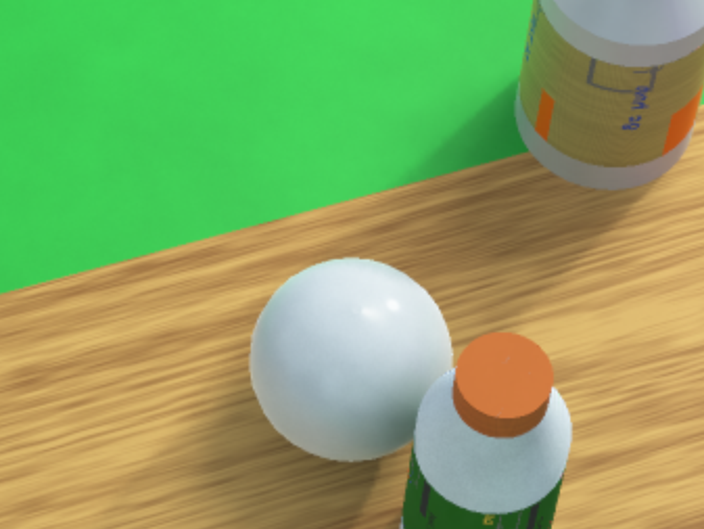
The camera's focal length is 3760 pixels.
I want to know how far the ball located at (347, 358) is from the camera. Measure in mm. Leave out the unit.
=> 1199
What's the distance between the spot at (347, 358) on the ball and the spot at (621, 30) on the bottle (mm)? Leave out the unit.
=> 143
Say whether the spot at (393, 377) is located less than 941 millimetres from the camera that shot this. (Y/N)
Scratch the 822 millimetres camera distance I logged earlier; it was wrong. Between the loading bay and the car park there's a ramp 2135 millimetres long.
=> N.
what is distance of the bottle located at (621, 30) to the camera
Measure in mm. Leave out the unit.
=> 1232
